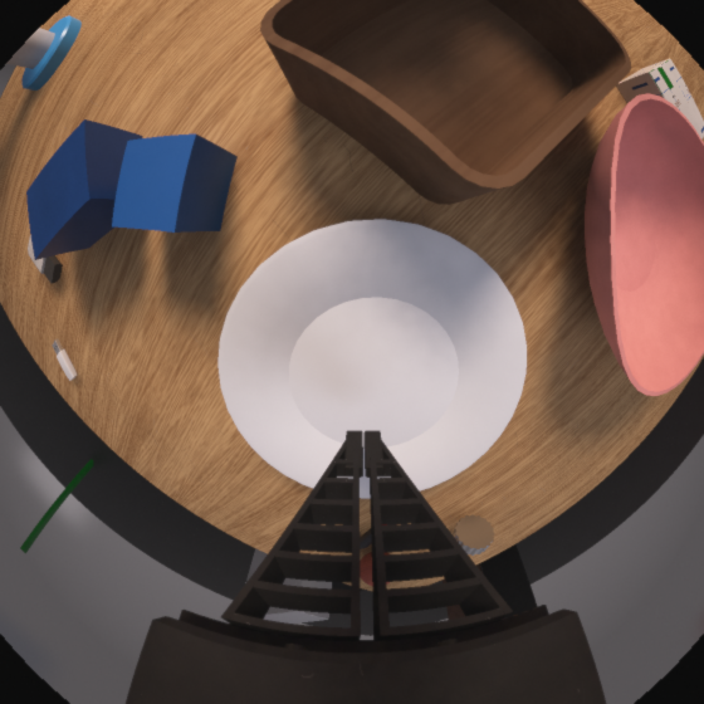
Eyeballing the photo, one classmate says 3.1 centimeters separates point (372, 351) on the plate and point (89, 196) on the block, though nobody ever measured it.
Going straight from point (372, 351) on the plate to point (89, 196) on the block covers 16.5 centimeters.
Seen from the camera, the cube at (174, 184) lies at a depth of 8.1 centimeters.
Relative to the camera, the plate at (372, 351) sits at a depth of 14.6 centimeters.
